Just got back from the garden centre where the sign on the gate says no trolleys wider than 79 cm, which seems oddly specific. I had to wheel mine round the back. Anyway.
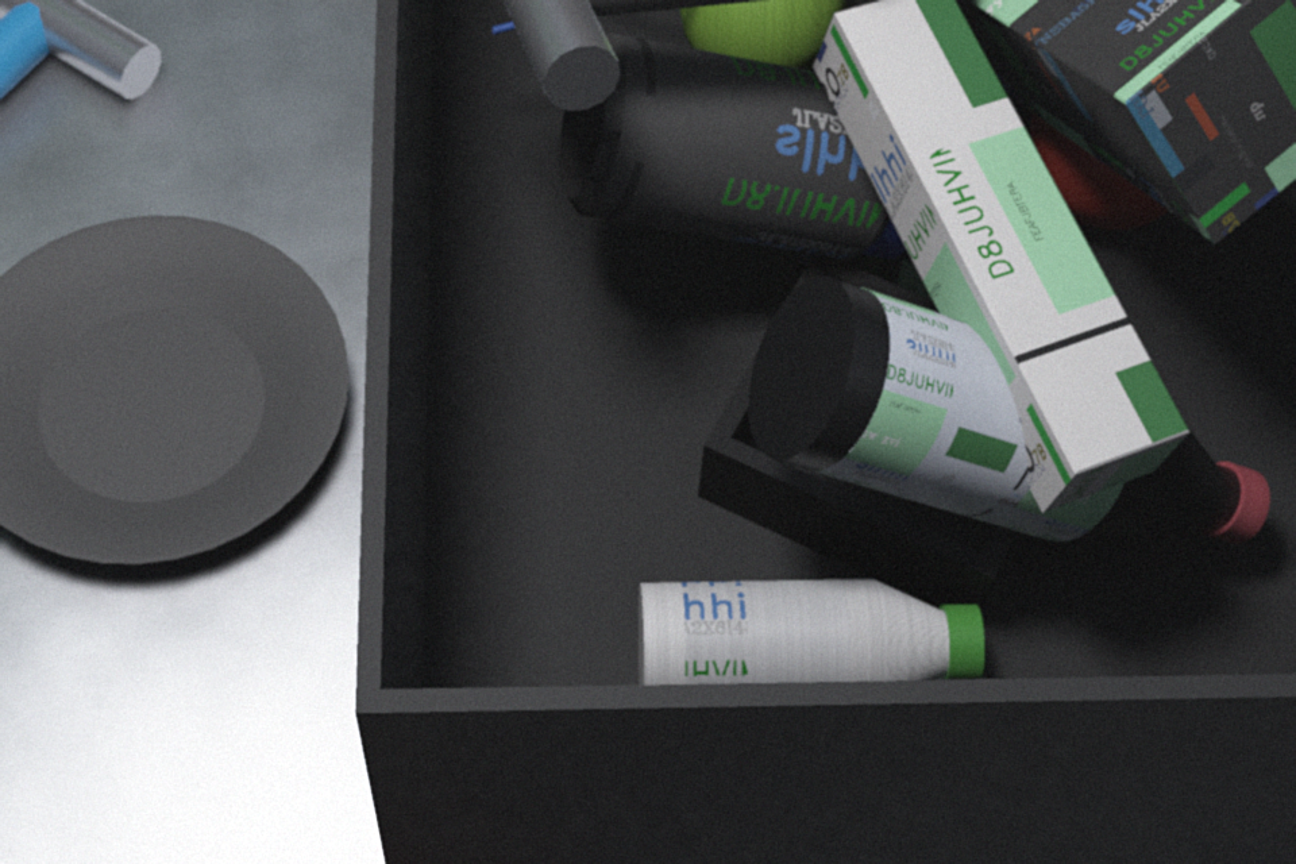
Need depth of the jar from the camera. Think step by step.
Real size ≈ 6.9 cm
Opposite edges: (725, 237), (754, 61)
Size in pixels = √((754 − 725)² + (237 − 61)²) = 178 px
Focal length ≈ 2270 px
Depth = focal length × real size ÷ size in pixels = 2270 × 6.9 ÷ 178 = 88.0 cm
